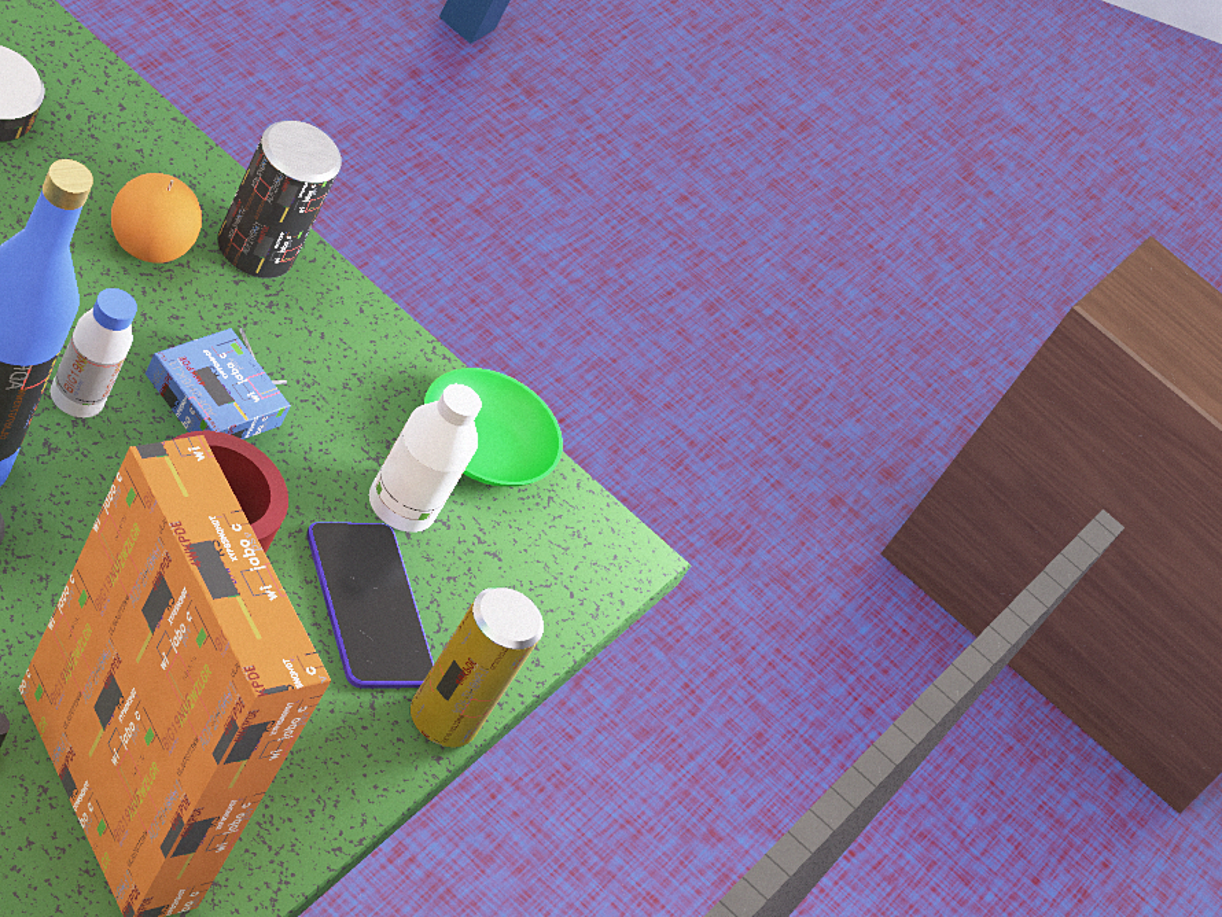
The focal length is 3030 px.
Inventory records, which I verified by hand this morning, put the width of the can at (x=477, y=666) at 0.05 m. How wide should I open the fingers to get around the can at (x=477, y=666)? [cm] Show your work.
Physical span = 5.0 cm (from the question)
So the width is 5.0 cm.
